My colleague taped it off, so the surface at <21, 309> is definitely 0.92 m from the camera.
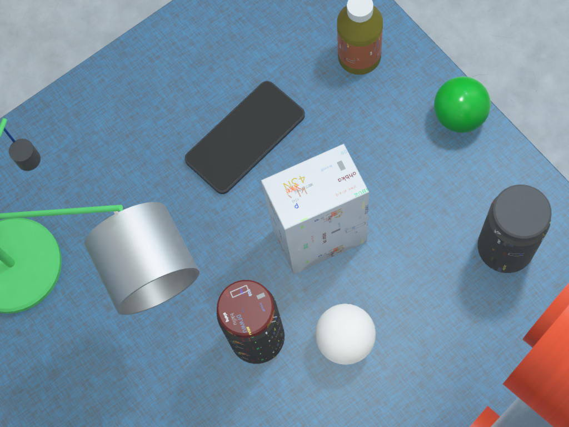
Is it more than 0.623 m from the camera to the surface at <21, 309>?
Yes
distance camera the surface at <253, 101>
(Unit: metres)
~0.98 m
